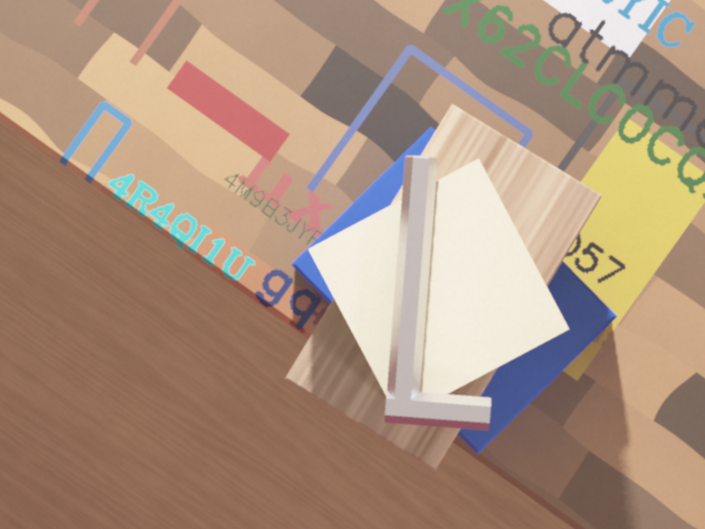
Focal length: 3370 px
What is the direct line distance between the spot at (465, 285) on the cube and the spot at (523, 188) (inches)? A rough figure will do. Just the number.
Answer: 2
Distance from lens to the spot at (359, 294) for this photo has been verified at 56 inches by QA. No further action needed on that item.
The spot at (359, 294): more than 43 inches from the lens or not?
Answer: Yep.
